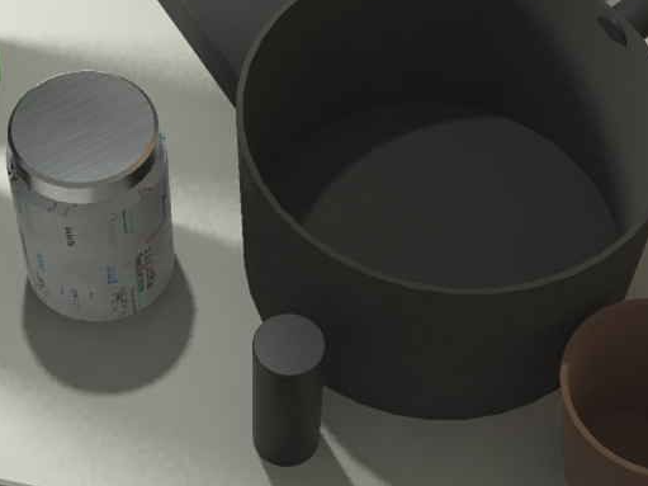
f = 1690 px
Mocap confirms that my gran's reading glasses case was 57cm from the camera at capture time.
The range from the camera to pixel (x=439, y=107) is 91cm.
